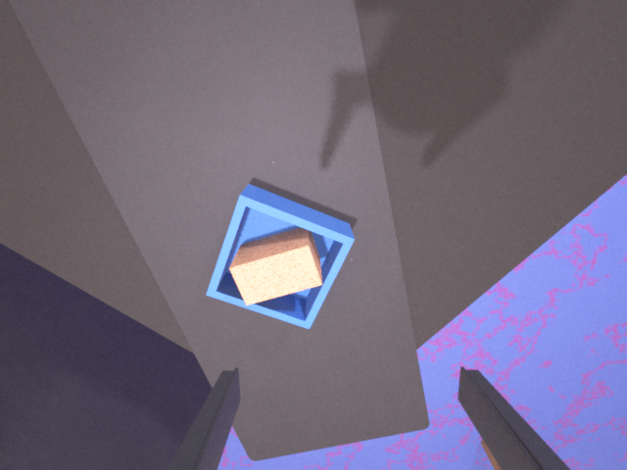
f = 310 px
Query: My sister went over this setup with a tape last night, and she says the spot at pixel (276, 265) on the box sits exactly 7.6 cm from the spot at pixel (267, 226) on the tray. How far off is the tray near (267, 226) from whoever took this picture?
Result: 42 cm from the camera.
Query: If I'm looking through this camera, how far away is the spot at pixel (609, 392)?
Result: The camera is 203.2 cm from the spot at pixel (609, 392).
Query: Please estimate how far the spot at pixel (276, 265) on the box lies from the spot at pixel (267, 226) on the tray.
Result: It's 7.6 cm, as stated.
